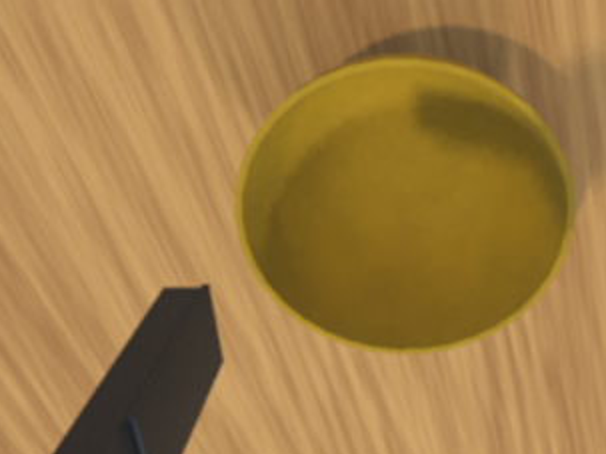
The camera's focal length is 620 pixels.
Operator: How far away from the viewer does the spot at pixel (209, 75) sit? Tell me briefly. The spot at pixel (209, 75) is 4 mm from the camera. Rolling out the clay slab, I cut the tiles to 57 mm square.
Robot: That 4 mm doesn't fit this picture. I'd estimate 307 mm.
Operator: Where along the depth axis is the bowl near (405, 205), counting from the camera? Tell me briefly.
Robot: It's roughly 321 mm from the lens.
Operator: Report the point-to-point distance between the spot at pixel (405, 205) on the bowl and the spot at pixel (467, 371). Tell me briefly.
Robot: About 124 mm.
